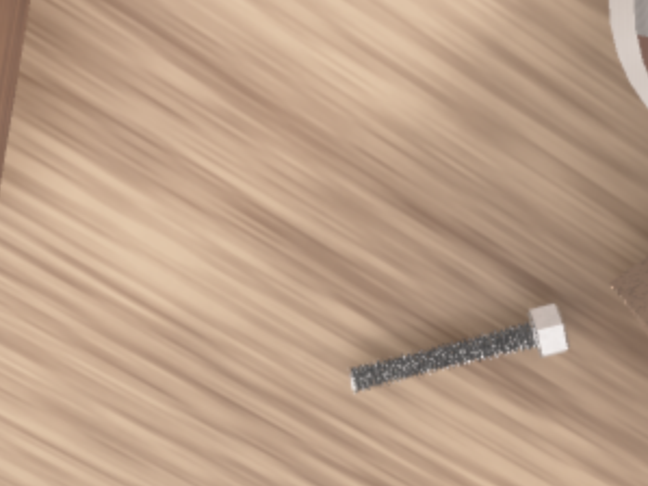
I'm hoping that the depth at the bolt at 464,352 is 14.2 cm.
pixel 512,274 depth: 18.2 cm
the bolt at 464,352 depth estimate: 18 cm
